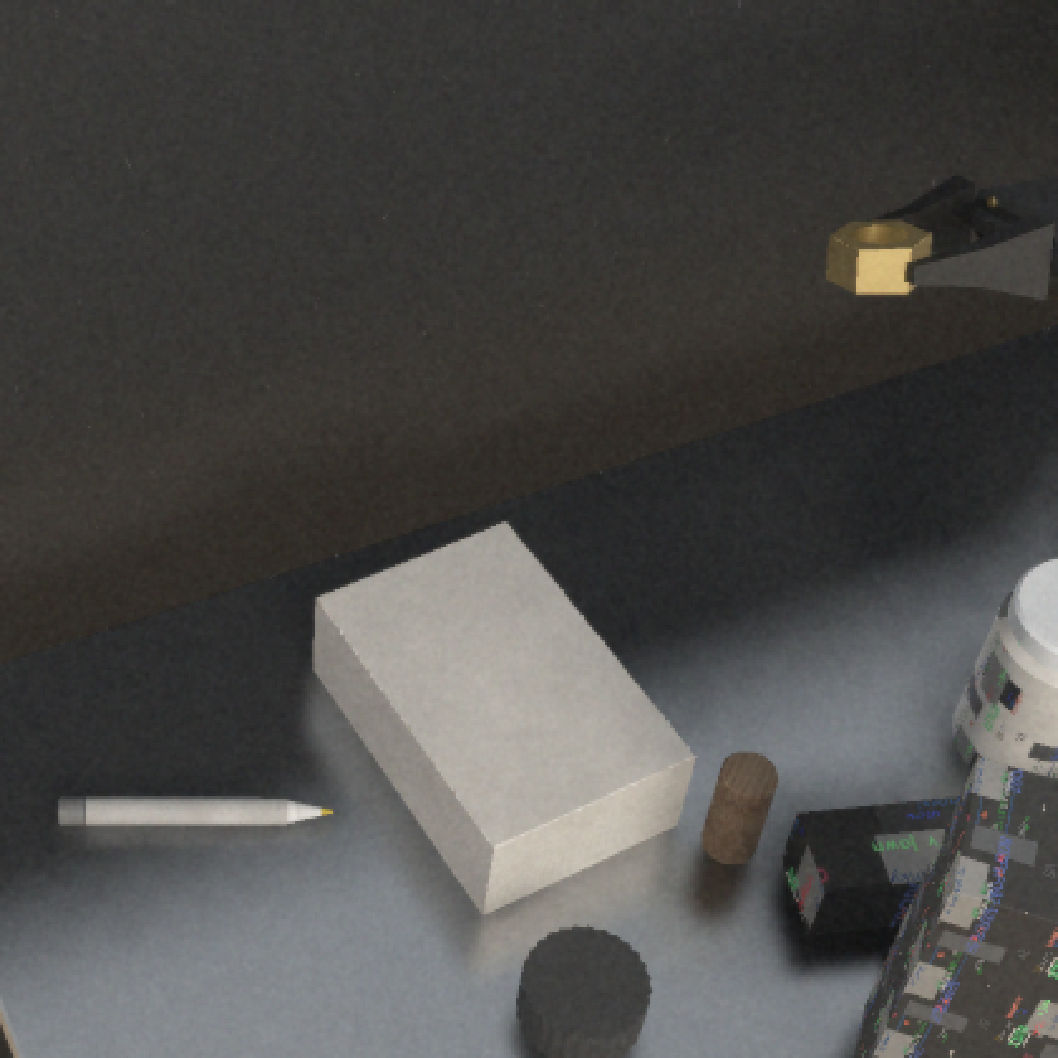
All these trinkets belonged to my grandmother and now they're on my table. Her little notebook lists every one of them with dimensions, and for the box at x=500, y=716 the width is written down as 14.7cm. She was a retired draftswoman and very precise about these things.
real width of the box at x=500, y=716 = 14.7cm
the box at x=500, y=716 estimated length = 21cm
